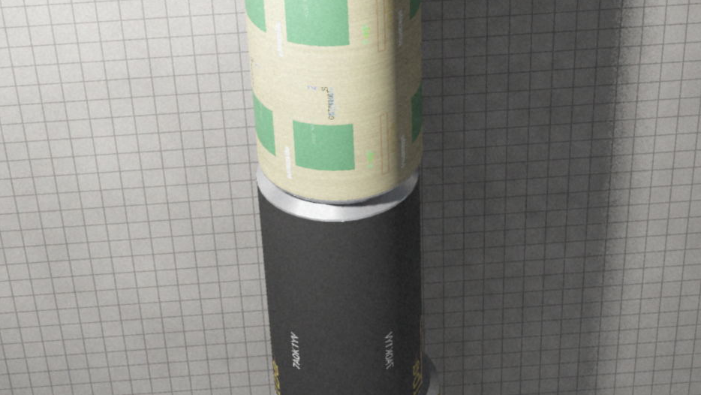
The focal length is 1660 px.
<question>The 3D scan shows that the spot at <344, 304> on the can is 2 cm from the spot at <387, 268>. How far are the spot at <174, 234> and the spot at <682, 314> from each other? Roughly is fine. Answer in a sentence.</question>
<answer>The direct distance between the spot at <174, 234> and the spot at <682, 314> works out to 22 cm.</answer>
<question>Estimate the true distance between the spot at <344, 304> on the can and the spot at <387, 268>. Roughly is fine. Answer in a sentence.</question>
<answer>The distance from the spot at <344, 304> on the can to the spot at <387, 268> is 2 cm.</answer>
